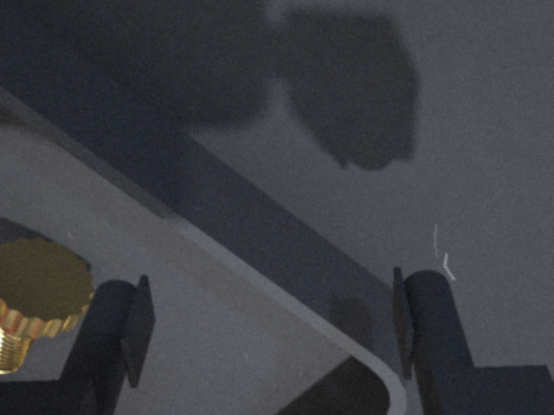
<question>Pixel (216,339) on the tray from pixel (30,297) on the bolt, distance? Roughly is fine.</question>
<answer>approx 7 centimeters</answer>
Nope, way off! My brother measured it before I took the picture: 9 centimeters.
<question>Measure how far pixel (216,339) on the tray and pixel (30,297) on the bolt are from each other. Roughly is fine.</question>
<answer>It comes to 9 centimeters.</answer>
